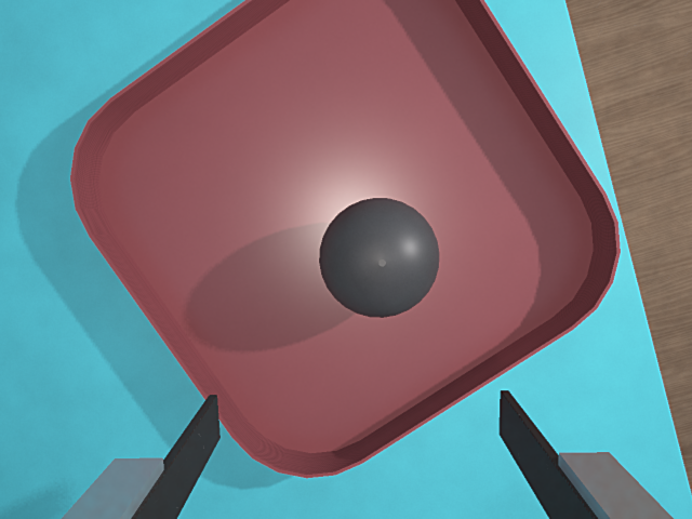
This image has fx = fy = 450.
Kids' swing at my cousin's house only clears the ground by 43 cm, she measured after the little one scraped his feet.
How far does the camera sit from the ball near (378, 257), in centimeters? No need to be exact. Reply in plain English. Close to 23 cm.
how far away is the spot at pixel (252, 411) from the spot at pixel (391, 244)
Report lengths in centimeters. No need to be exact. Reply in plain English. Around 17 cm.
